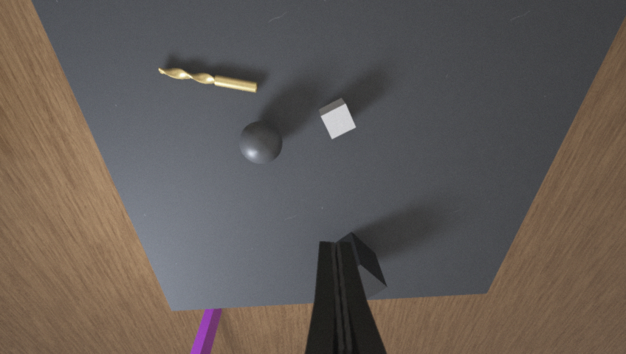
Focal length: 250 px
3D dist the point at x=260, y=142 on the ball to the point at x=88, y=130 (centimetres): 124.3
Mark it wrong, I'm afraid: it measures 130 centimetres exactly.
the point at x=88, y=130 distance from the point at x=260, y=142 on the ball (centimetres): 130
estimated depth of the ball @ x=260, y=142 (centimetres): 24.5
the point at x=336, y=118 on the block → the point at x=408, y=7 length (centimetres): 11.9
